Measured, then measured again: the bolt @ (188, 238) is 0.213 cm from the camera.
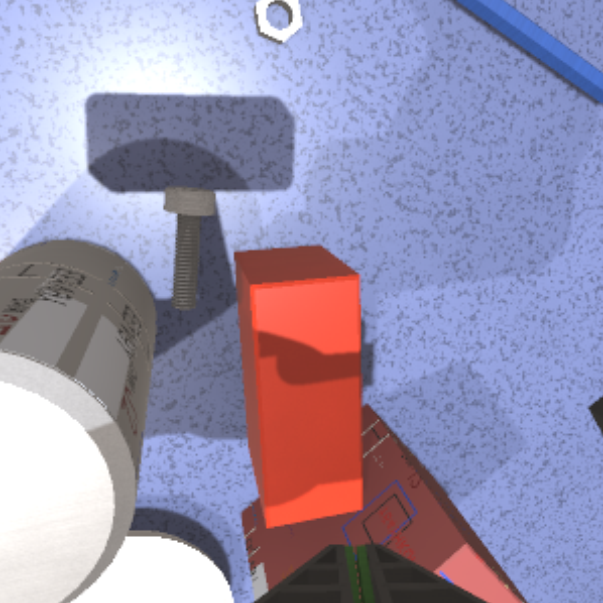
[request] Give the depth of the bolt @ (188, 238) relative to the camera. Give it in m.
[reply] 0.213 cm can't be right. It looks like about 0.213 meters.
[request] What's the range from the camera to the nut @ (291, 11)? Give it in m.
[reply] 0.202 meters.
